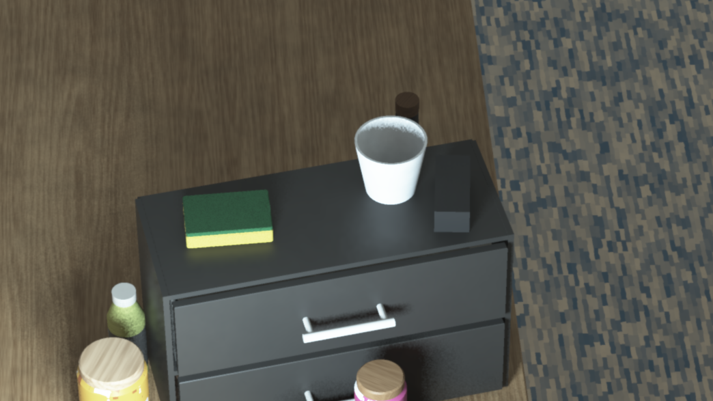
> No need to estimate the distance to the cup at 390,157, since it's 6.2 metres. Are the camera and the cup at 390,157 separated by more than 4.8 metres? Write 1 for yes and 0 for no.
1
